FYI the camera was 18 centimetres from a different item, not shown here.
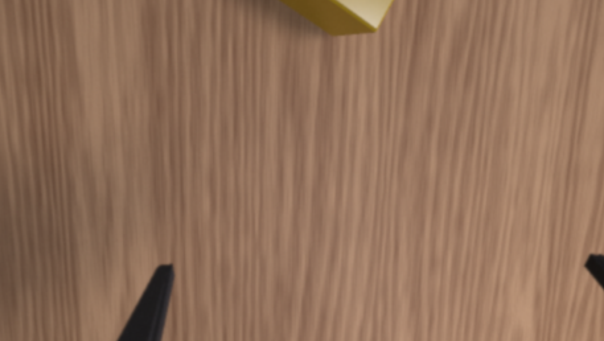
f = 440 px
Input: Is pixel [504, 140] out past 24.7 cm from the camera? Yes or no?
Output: yes
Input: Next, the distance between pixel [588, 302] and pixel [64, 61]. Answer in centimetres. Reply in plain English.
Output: It comes to 39.2 cm.
